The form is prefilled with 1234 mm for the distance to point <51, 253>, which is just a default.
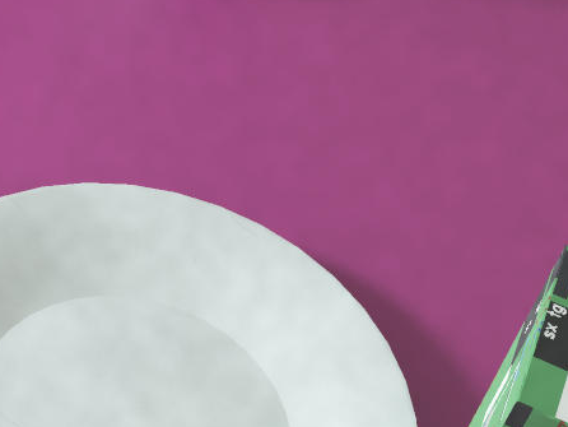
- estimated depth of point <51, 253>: 1026 mm
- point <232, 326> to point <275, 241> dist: 50 mm
